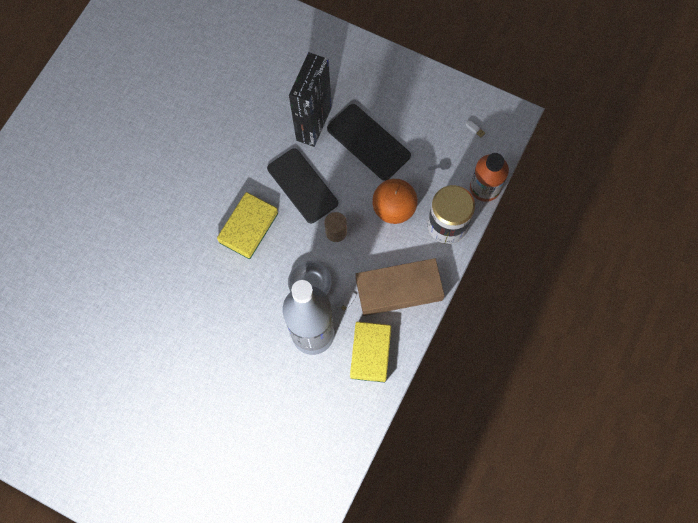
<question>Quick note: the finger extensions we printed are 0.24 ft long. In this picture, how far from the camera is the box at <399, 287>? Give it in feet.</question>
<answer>about 4.8 ft</answer>
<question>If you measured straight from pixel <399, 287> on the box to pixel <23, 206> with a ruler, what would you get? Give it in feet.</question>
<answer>about 2.4 ft</answer>
